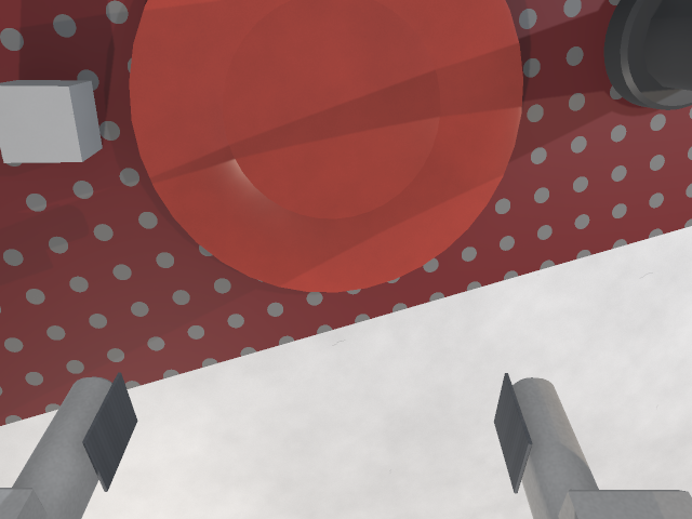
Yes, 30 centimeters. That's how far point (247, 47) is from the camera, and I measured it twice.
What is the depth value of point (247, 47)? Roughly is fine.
30 centimeters
